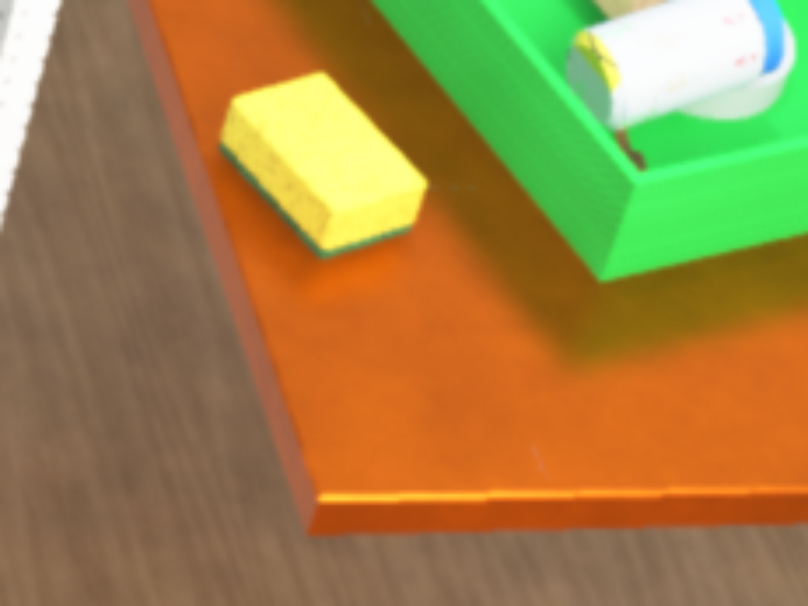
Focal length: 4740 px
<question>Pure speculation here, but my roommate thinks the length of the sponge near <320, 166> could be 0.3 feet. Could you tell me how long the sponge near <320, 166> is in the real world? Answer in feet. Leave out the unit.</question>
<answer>0.4</answer>
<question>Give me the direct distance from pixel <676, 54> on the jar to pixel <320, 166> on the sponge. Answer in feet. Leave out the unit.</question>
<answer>0.8</answer>
